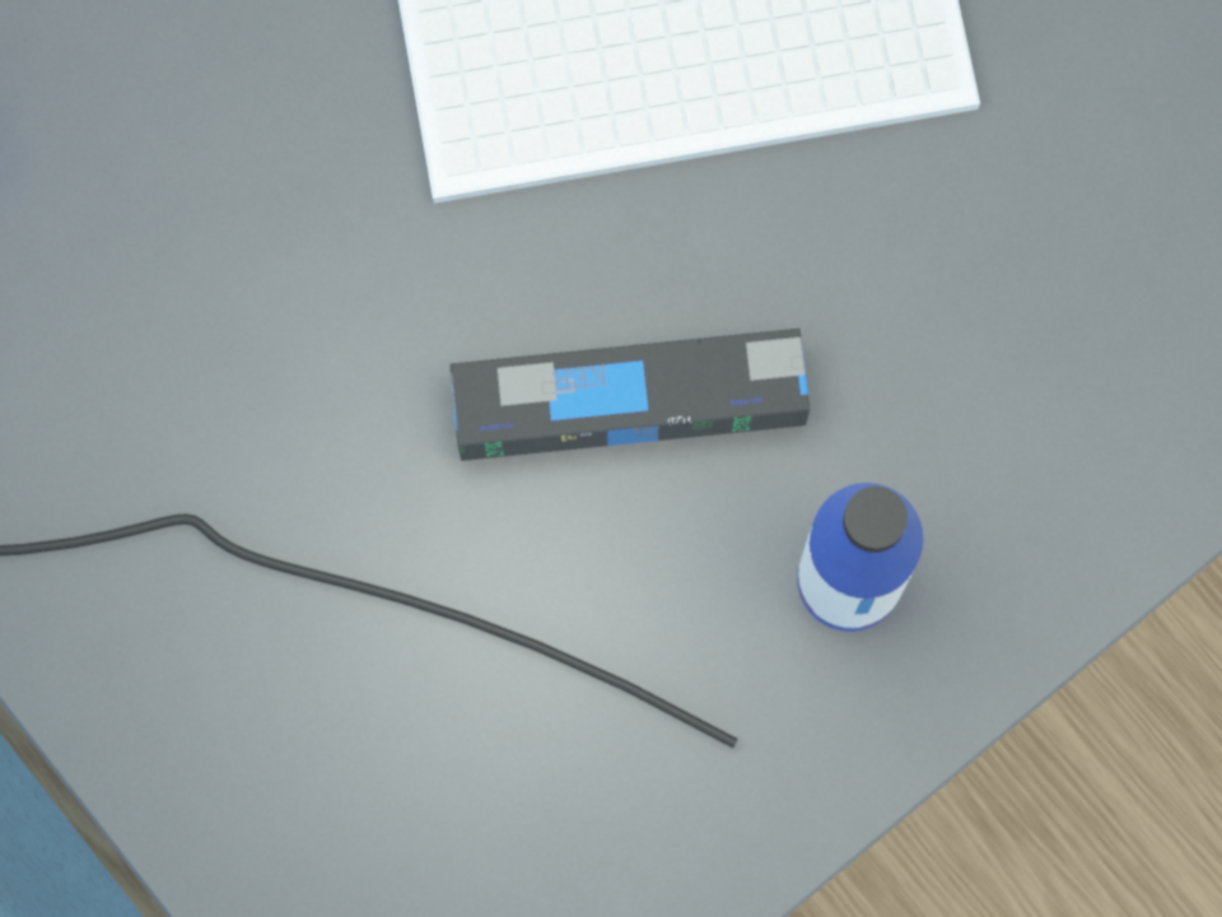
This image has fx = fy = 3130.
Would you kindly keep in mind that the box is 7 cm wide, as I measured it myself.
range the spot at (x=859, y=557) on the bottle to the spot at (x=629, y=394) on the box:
26 cm.
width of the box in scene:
7 cm.
